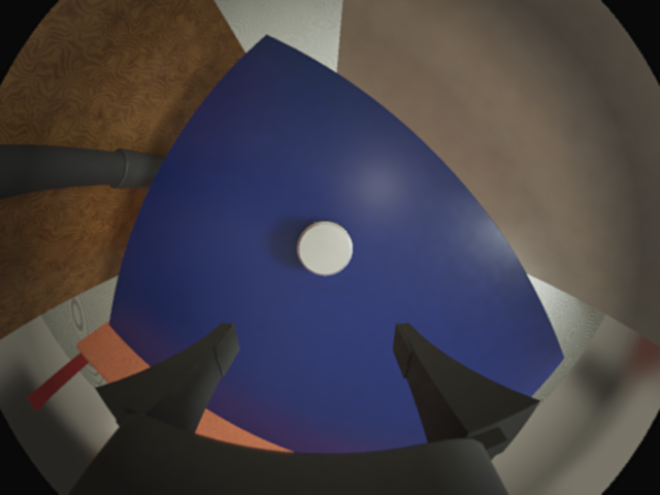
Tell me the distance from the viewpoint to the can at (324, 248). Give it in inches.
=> About 14 inches.
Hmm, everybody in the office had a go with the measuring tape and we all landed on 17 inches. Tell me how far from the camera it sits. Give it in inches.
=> 17 inches.
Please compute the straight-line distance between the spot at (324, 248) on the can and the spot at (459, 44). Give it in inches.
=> About 25 inches.
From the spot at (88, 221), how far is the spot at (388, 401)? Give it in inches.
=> About 44 inches.
